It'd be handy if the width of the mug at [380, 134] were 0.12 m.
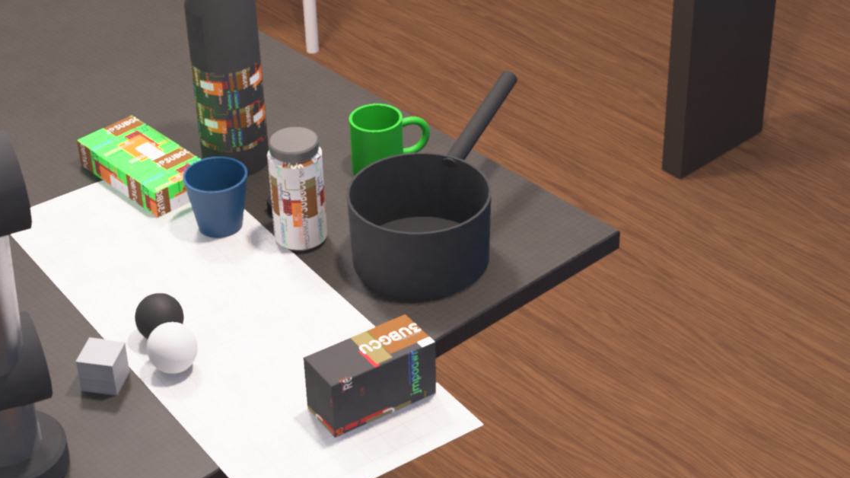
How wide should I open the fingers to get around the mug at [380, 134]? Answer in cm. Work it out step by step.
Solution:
Depth ≈ 227.0 cm
Endpoints: (350, 143), (420, 117)
Apparent size = √((420 − 350)² + (143 − 117)²) = 75 px
Focal length ≈ 1790 px
Real size = depth × apparent size / focal length = 227.0 × 75 / 1790 = 9.5 cm
